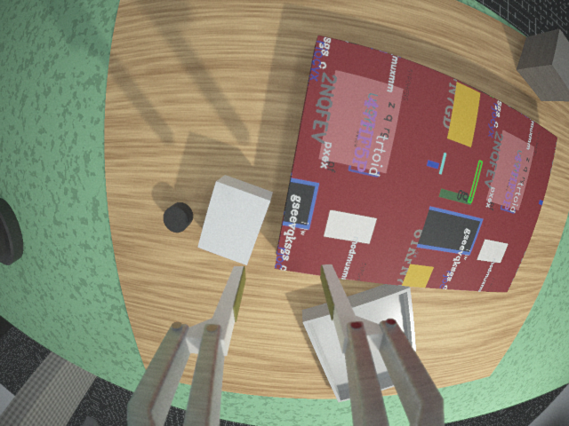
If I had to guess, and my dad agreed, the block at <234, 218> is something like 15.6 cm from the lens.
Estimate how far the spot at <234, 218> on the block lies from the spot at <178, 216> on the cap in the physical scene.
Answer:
4.9 cm
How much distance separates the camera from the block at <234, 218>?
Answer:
18.1 cm
